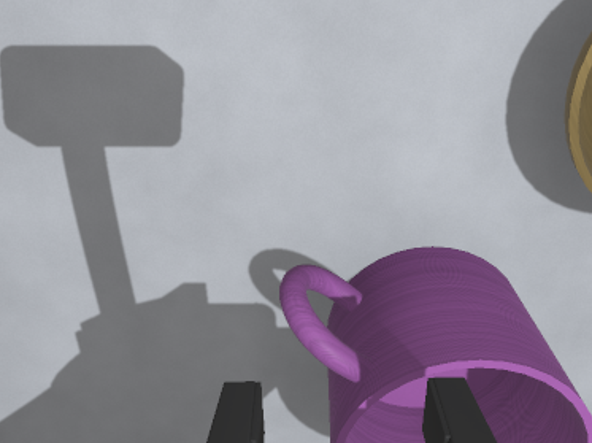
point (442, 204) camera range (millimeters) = 231
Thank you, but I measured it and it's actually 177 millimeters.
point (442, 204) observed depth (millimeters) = 177
